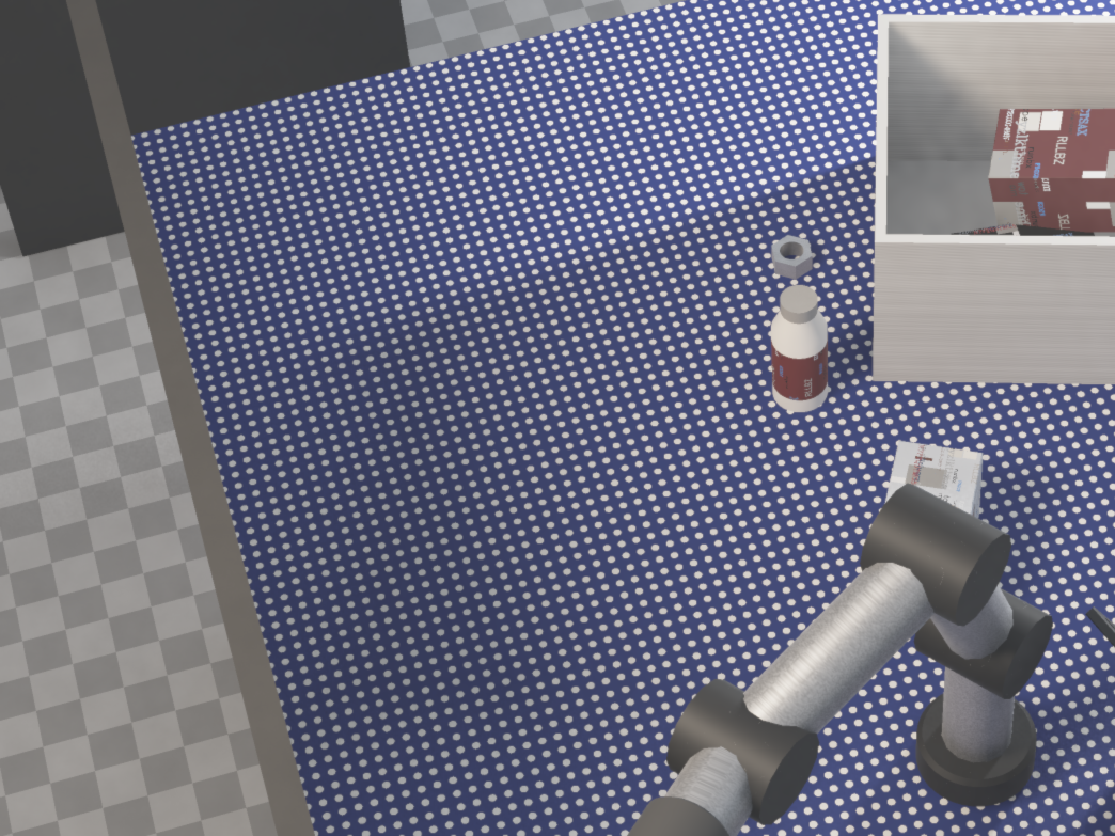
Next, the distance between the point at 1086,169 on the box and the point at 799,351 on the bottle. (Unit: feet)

0.9

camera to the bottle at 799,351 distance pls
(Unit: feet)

7.6

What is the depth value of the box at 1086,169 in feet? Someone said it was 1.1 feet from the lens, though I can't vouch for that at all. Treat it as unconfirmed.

7.7

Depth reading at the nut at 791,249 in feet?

8.2

